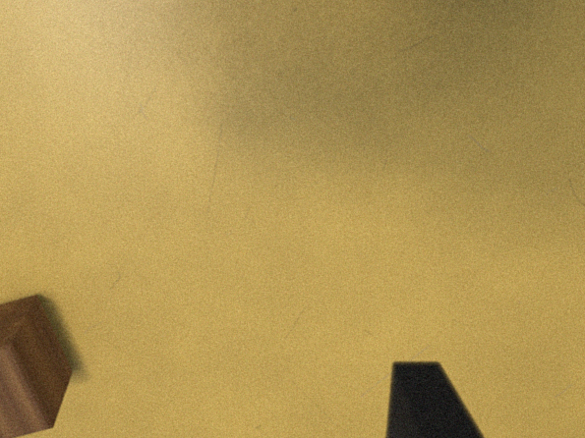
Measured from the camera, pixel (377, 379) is 33 centimeters away.
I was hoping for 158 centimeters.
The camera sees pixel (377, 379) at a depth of 33 centimeters.
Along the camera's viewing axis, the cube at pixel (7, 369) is 27 centimeters out.
